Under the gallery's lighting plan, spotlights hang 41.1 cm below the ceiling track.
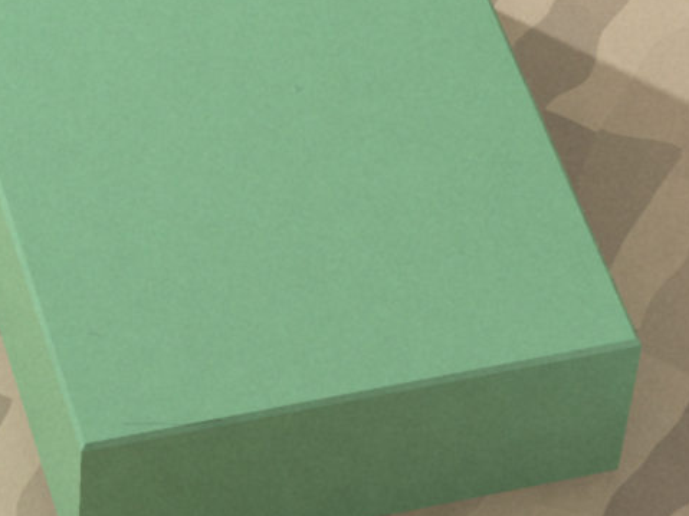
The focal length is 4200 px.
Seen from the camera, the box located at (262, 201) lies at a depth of 62.8 cm.
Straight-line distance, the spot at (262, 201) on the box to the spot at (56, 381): 4.5 cm.
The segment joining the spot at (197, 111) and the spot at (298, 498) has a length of 6.3 cm.
